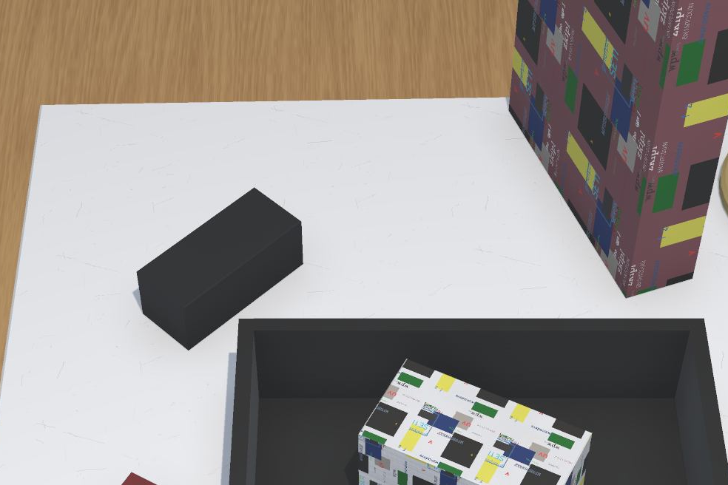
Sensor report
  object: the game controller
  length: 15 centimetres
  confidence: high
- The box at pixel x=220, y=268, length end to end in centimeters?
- Somewhere around 12 centimetres.
